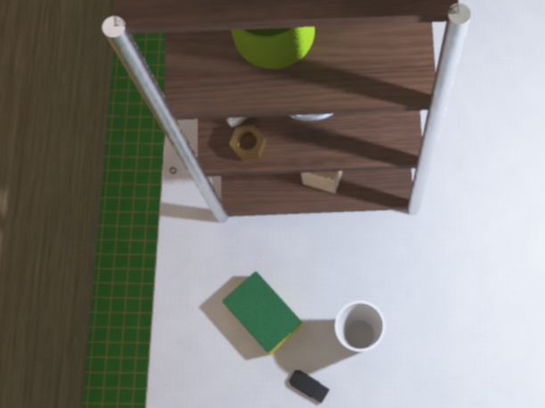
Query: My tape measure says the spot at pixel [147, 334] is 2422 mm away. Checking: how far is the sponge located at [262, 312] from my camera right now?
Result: 1423 mm
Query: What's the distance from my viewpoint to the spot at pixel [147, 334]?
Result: 2422 mm
